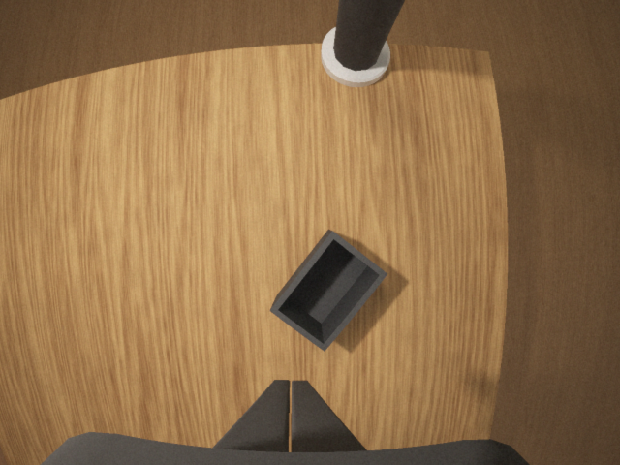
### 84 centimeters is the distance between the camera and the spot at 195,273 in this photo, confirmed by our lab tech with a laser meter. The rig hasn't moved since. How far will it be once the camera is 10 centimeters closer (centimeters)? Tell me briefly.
Going by the figure you gave, it's 74 centimeters.

